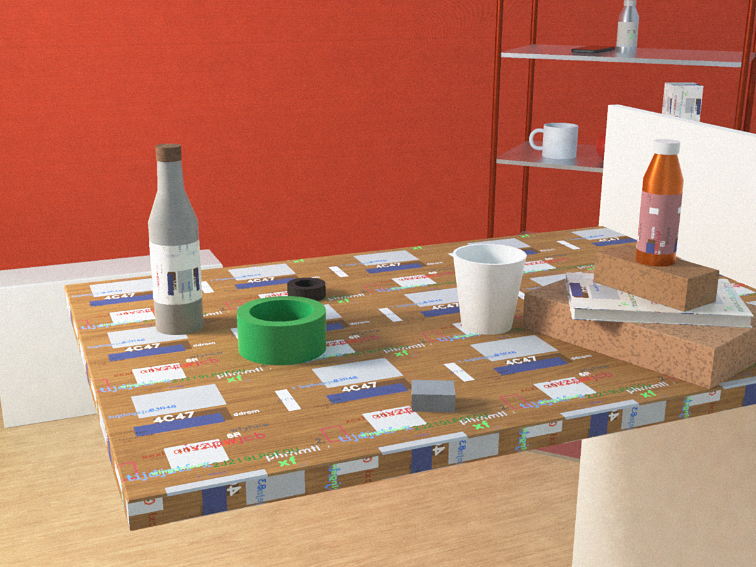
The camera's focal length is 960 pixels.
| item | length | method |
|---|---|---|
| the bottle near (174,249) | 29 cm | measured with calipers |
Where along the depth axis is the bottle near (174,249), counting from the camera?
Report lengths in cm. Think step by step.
Actual span = 29.0 cm, as given
Endpoints: (168, 144), (179, 334)
Span in the image = √((179 - 168)² + (334 - 144)²) = 190 px
Distance = focal length · actual span / span in the image = 960 · 29.0 / 190 = 146.5 cm
